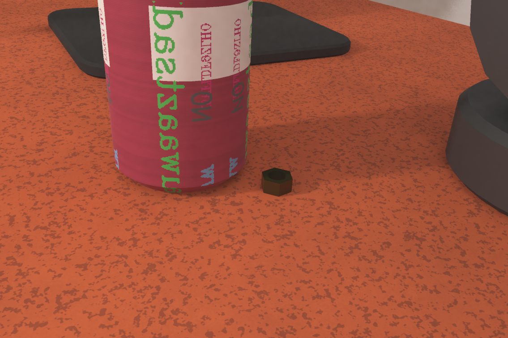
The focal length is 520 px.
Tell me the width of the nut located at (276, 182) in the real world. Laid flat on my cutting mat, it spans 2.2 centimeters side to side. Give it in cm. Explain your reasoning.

True size = 2.2 cm (from the question)
There's nothing to calculate: the width is 2.2 cm.
